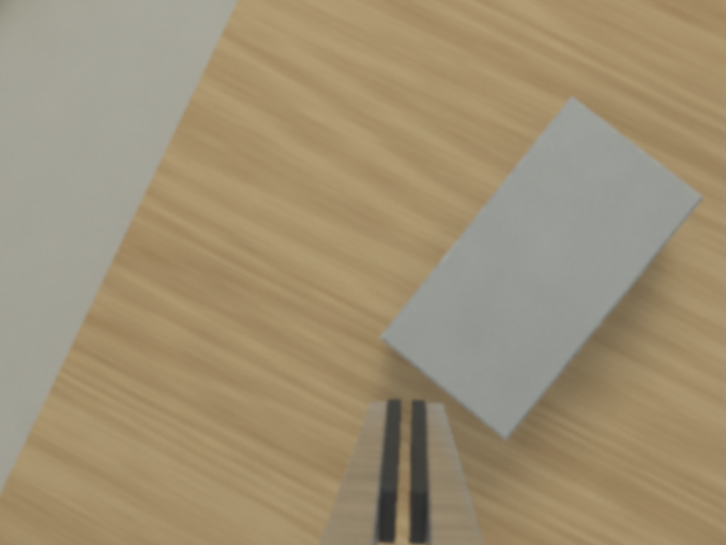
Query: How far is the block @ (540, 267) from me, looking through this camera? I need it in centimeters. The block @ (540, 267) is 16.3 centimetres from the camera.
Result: 16.3
